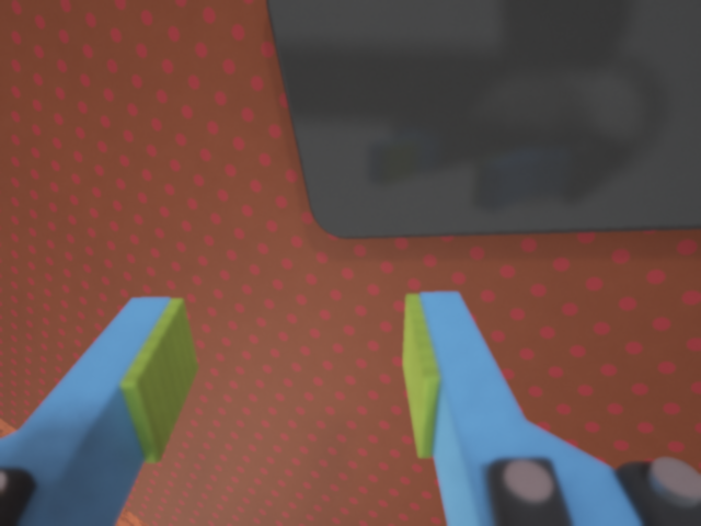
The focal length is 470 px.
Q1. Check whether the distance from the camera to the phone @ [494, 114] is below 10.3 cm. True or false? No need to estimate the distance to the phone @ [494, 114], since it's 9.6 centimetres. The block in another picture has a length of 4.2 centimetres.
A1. true

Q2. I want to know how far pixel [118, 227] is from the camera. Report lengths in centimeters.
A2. 16.1 cm

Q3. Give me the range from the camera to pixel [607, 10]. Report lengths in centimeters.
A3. 8.2 cm

